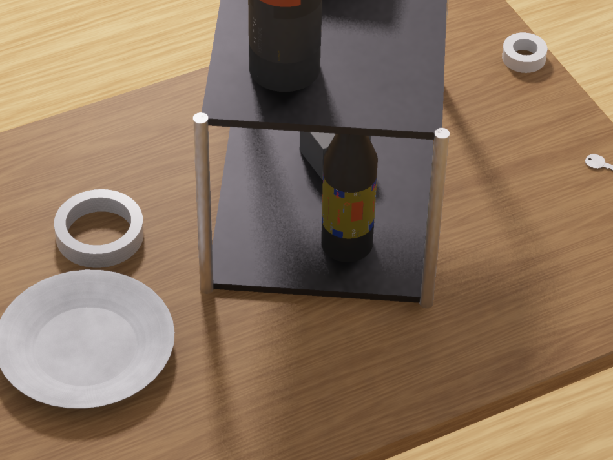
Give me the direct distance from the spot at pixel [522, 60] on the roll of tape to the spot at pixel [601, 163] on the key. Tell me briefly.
About 19 cm.

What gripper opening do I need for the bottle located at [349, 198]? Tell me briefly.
Something like 6 cm.

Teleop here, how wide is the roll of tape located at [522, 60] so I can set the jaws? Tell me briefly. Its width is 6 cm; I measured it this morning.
It's 6 cm, as stated.

